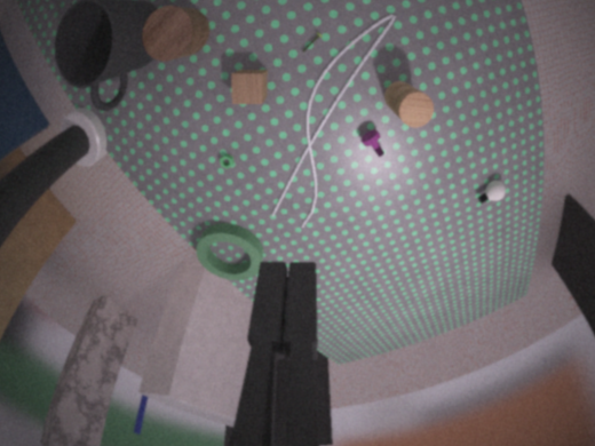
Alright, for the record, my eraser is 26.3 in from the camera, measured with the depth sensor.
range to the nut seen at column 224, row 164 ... 13.3 in
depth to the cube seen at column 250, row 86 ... 9.7 in
